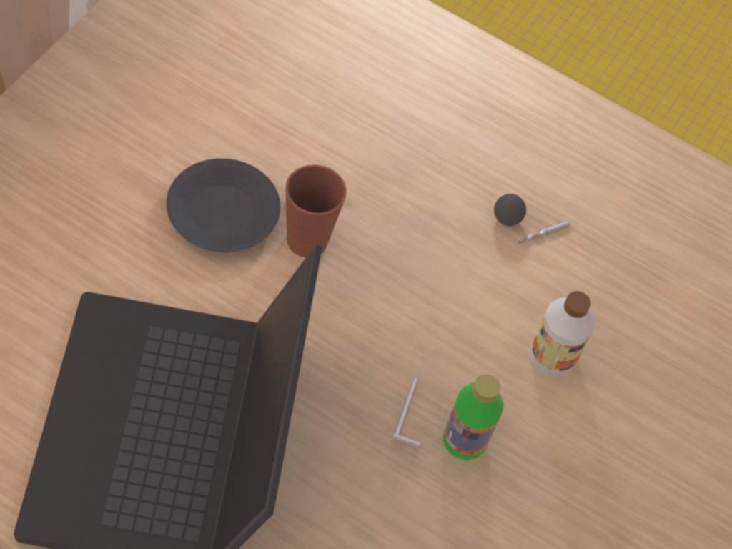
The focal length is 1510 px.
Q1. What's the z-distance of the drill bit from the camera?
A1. 6.6 feet.

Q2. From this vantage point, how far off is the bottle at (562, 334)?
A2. 5.9 feet.

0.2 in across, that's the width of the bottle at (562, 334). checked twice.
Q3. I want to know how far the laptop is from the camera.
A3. 5.8 feet.

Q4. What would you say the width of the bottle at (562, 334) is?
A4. It looks closer to 0.2 feet, so I'd double-check that 0.2 in.

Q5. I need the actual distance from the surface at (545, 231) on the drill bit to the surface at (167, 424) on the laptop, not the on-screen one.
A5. 1.9 feet.

